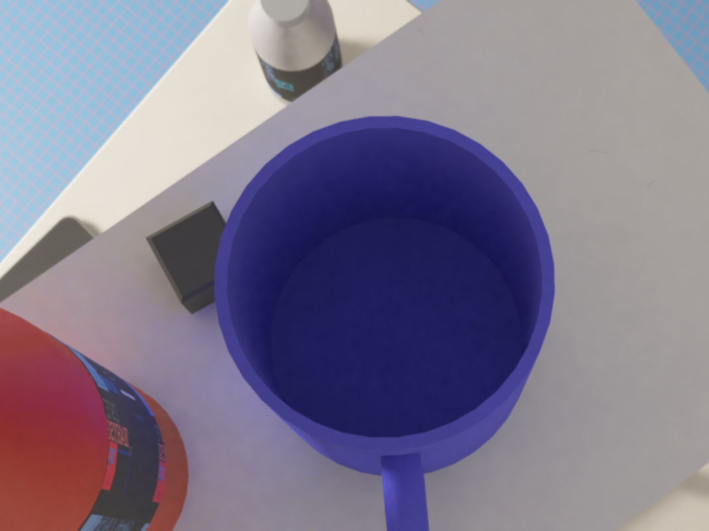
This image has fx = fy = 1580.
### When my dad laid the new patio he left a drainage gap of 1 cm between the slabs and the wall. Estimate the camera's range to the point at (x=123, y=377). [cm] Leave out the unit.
47.7

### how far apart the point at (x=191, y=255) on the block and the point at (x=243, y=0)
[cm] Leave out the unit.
69.7

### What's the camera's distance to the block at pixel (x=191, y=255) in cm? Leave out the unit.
46

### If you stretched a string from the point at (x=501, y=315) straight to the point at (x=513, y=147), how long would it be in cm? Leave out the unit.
5.3

